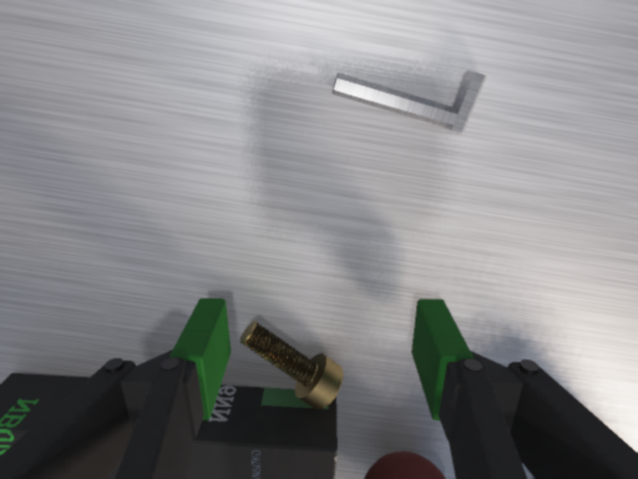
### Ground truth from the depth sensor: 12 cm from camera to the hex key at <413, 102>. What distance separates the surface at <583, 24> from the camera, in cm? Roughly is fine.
12 cm

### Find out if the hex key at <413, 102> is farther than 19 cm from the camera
no

